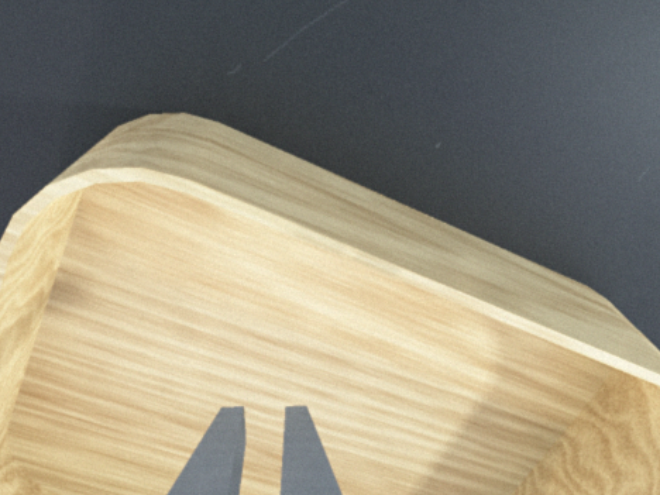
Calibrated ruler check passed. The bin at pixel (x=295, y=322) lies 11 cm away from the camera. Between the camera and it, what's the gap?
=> 11 cm
